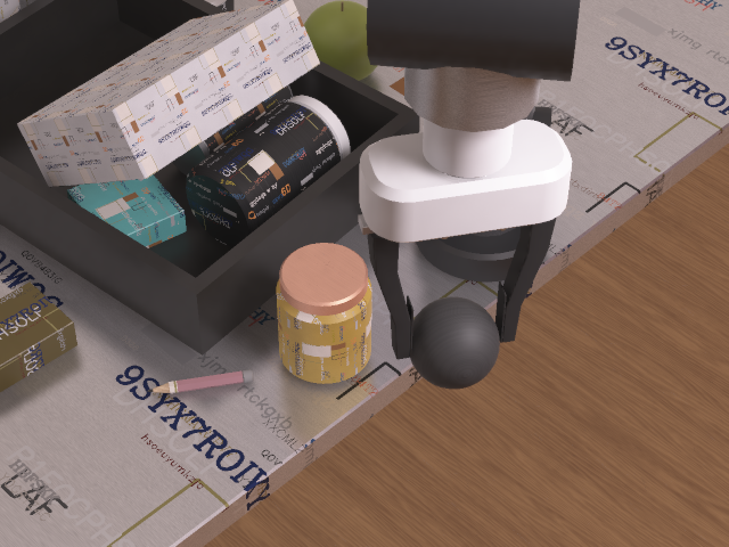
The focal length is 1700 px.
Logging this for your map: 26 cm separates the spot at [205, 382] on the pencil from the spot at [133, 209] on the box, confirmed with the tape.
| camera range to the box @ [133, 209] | 195.9 cm. |
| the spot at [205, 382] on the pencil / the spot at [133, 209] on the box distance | 26 cm. |
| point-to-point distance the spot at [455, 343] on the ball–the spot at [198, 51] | 69.2 cm. |
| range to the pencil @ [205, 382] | 181.1 cm. |
